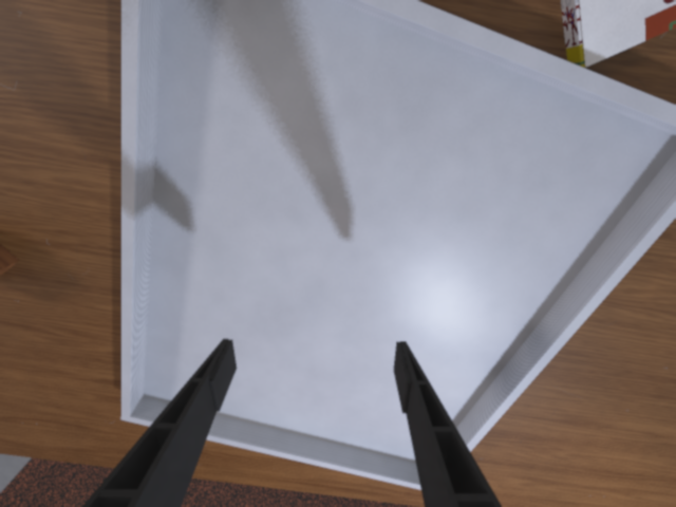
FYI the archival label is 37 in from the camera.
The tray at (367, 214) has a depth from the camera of 7 in.
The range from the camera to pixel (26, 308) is 8.8 in.
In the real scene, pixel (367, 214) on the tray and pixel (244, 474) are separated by 11.5 in, point to point.
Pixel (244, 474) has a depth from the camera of 12.1 in.
